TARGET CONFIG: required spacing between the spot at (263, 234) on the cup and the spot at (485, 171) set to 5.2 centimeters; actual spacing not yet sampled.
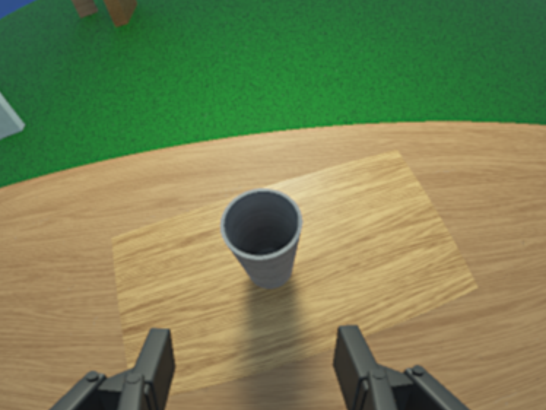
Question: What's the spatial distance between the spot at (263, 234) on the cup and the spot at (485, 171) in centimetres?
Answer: approx. 31.6 centimeters

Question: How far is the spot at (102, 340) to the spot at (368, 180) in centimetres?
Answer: approx. 35.9 centimeters

